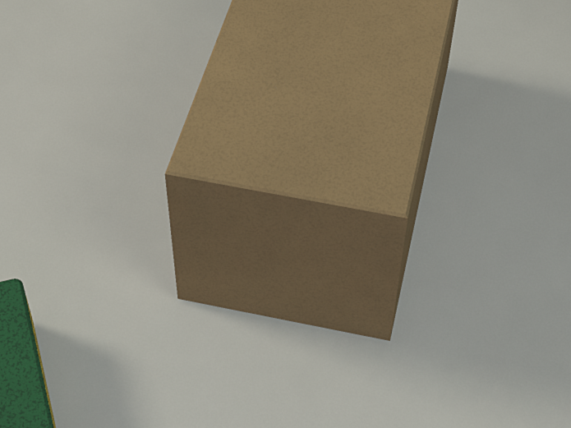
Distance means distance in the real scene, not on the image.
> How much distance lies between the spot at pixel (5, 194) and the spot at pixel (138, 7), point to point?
11.2 cm
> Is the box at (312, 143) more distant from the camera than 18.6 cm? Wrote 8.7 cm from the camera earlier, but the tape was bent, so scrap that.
yes
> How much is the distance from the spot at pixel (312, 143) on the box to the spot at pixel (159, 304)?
8.6 cm
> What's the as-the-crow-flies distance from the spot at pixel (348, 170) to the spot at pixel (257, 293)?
6.2 cm
